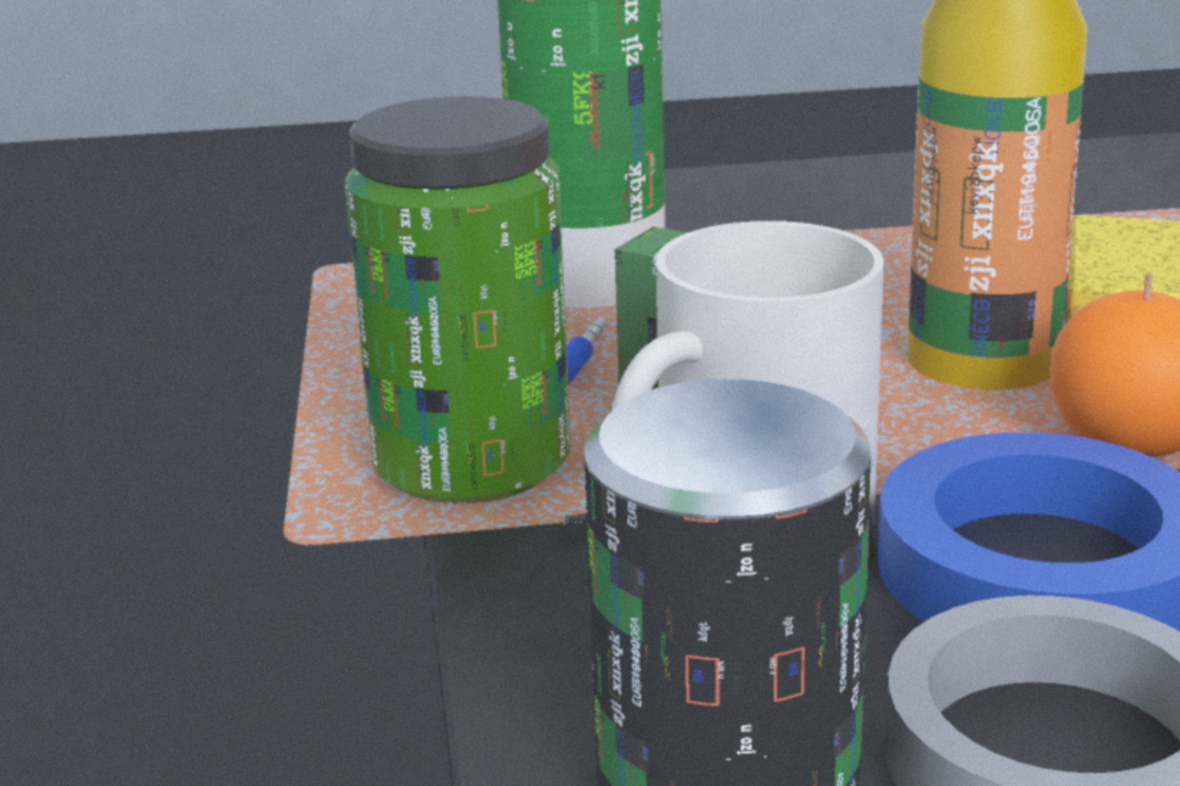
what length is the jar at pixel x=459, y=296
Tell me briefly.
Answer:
I make the jar at pixel x=459, y=296 about 5.9 inches.
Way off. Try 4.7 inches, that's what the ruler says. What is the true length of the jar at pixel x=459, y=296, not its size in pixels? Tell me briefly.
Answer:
4.7 inches end to end.
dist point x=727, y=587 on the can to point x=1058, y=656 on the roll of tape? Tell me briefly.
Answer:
I get 4.8 inches.
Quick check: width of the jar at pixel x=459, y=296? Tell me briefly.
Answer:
2.3 inches wide.
